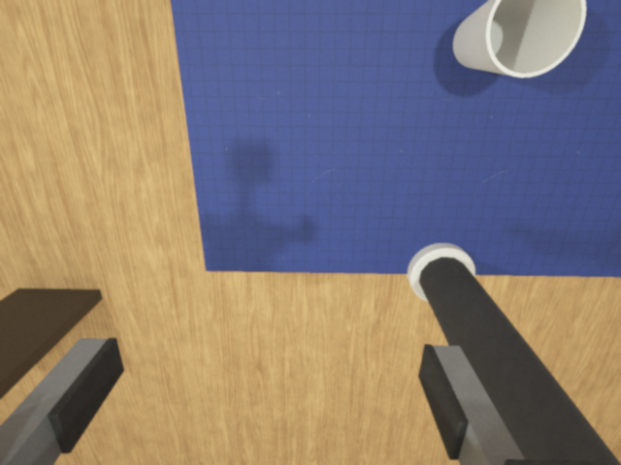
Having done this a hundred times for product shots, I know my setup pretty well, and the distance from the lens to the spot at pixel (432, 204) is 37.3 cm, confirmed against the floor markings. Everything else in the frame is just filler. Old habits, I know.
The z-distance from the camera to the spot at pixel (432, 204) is 37.3 cm.
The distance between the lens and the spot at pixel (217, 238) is 39.4 cm.
